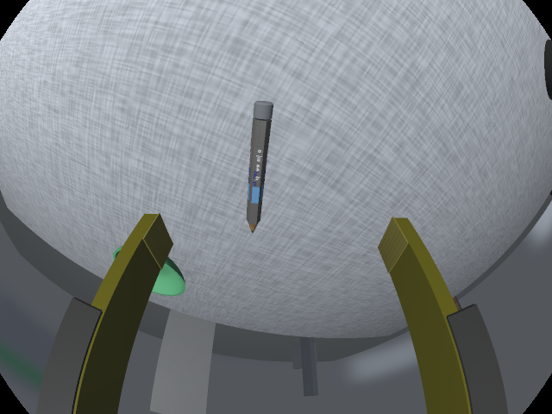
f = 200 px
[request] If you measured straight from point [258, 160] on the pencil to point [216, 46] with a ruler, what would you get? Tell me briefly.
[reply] Approximately 73 mm.
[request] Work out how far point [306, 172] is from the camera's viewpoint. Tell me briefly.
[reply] Depth: 132 mm.
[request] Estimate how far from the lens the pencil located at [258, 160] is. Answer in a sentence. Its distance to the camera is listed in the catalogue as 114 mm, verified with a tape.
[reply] It's 114 mm, as stated.
